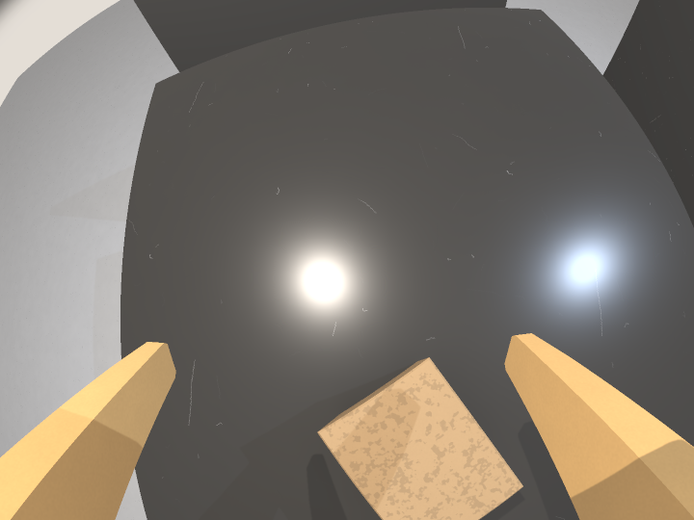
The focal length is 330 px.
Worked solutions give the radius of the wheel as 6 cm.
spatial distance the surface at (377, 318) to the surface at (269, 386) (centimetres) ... 8
